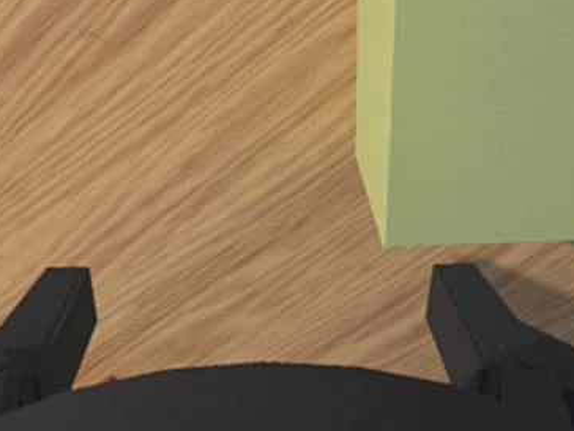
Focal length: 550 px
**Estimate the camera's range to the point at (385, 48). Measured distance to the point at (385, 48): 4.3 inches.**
Depth: 4.3 inches.

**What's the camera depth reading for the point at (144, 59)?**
Depth: 6.1 inches.

